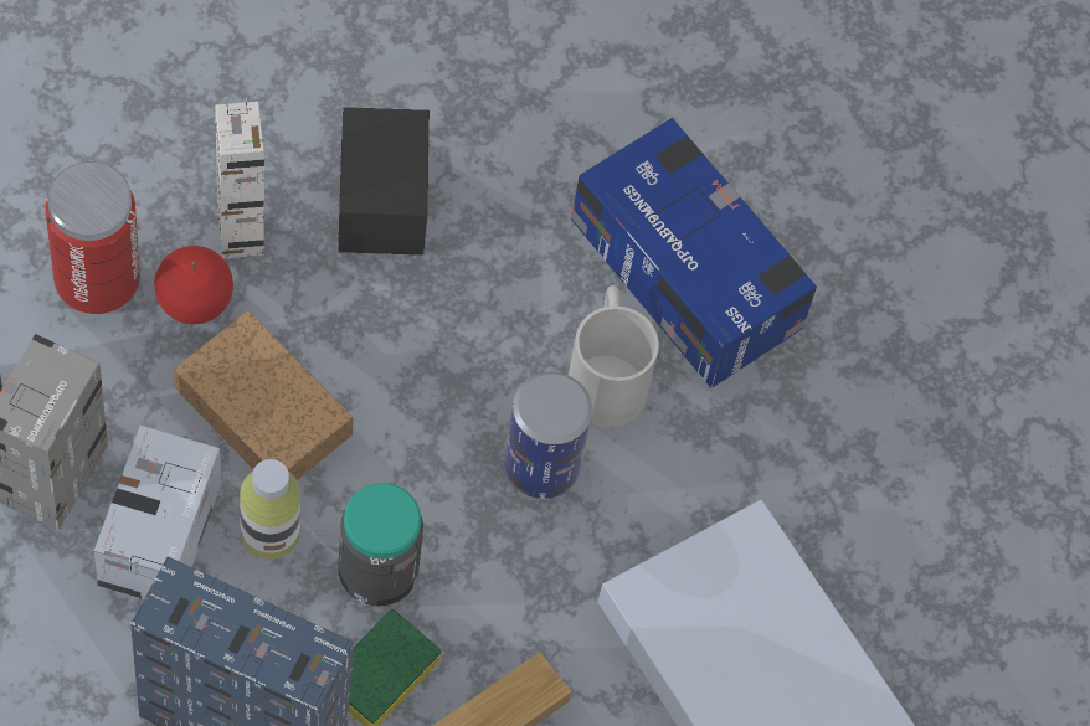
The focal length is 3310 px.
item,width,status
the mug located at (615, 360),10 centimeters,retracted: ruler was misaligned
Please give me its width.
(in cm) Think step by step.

Distance ~ 286.5 cm
Edges: (574, 347), (653, 367)
Apparent size = sqrt((653 - 574)**2 + (367 - 347)**2) = 81 px
Physical size = distance * apparent size / focal length = 286.5 * 81 / 3310 = 7.0 cm
